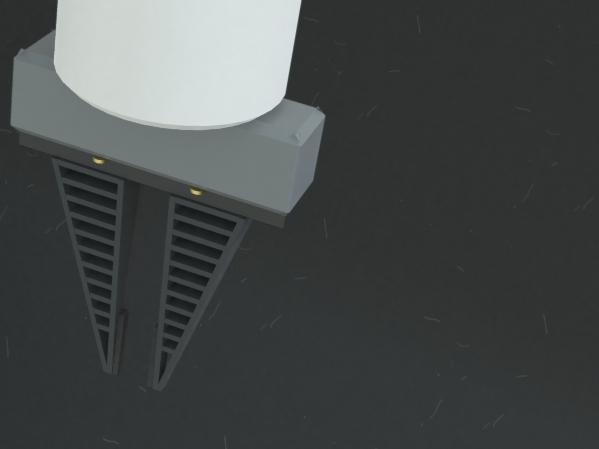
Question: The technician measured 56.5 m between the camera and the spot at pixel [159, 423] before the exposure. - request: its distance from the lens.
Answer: It looks closer to 56.5 inches, so I'd double-check that 56.5 m.

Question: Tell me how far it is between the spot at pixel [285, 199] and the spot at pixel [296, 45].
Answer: 45 inches.

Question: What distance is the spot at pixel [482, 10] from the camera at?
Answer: 60.4 inches.

